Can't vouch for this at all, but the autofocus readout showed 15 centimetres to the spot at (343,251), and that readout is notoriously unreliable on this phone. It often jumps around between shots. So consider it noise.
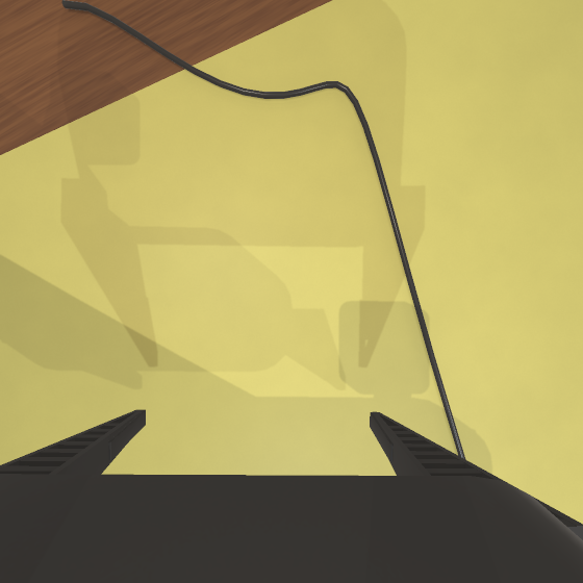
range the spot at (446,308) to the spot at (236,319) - 11.8 centimetres
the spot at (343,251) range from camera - 15.2 centimetres
